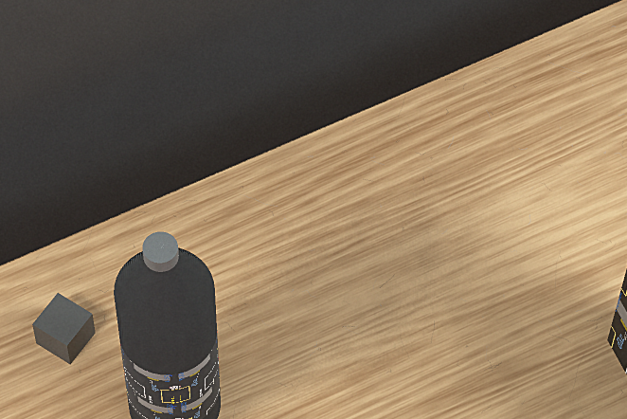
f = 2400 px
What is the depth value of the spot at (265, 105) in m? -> The camera is 2.6 m from the spot at (265, 105).
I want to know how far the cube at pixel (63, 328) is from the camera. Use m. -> 2.28 m or so.
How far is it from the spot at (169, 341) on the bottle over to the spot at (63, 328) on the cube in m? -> The distance is about 0.23 m.
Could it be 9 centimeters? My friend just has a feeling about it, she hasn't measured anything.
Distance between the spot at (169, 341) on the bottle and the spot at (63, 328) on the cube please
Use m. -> 0.23 m
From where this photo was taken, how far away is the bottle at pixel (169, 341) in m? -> Around 2.07 m.
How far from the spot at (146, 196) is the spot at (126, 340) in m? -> I'd say 0.54 m.
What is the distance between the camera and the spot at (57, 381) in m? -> Depth: 2.29 m.
